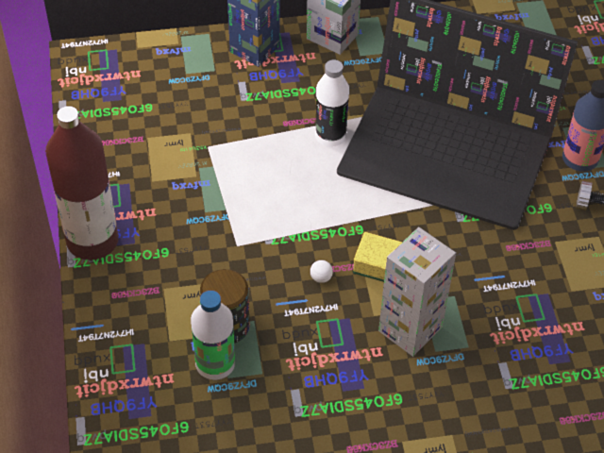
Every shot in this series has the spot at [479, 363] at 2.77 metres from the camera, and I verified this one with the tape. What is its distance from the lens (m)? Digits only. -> 2.77
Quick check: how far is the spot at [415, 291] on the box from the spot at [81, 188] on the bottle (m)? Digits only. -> 0.74
